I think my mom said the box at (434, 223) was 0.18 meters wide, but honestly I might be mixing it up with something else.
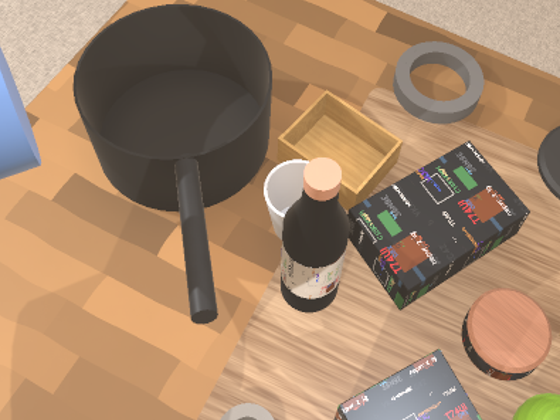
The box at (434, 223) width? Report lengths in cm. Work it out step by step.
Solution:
Depth ≈ 78.5 cm
Edges: (407, 176), (466, 266)
Size in pixels = √((466 - 407)² + (266 - 176)²) = 108 px
Focal length ≈ 750 px
True size = depth · size in pixels / focal length = 78.5 · 108 / 750 = 11.3 cm
